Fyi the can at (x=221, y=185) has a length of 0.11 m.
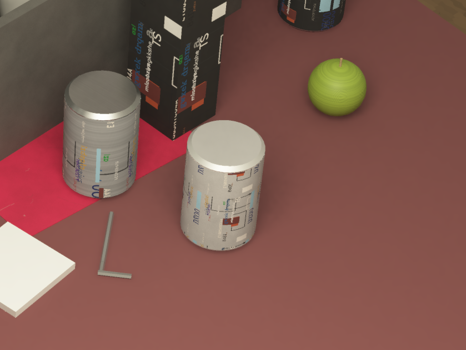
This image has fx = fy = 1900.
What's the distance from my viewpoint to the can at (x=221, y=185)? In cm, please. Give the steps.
True size = 11.0 cm (given)
Endpoints: (213, 250), (229, 120)
Size in pixels = √((229 − 213)² + (250 − 120)²) = 131 px
Depth = focal length × true size / size in pixels = 1900 × 11.0 / 131 = 159.5 cm
